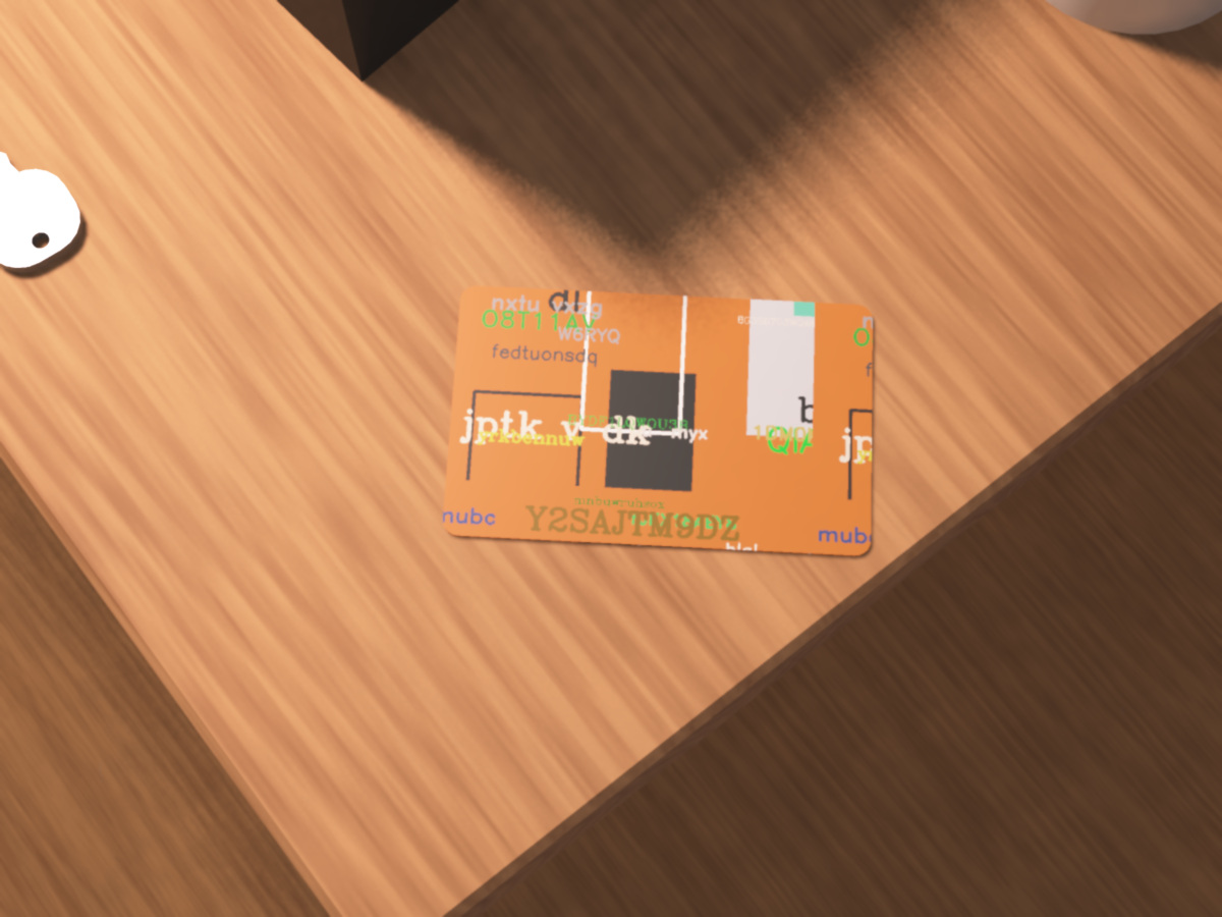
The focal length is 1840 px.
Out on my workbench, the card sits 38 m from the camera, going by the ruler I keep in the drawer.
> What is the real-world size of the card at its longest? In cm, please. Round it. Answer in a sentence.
That's around 9 cm.
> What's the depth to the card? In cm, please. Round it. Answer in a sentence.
It looks closer to 38 cm, so I'd double-check that 38 m.
